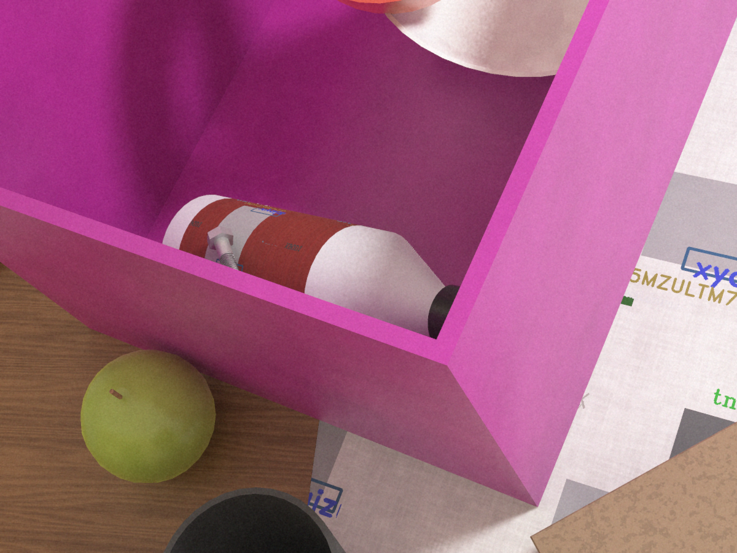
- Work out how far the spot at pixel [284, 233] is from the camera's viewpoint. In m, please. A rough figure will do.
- 0.59 m
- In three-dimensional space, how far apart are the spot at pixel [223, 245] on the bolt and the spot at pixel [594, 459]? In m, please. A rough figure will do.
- 0.22 m
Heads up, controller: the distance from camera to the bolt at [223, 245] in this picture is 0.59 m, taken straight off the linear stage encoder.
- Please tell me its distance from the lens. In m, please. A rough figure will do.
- 0.59 m
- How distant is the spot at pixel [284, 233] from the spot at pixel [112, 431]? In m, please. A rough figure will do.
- 0.14 m
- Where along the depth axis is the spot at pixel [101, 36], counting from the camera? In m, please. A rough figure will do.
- 0.63 m
